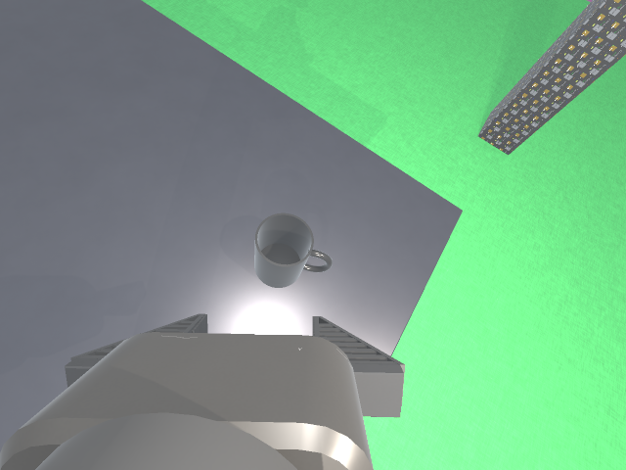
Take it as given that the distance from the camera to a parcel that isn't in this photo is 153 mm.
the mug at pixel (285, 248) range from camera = 483 mm
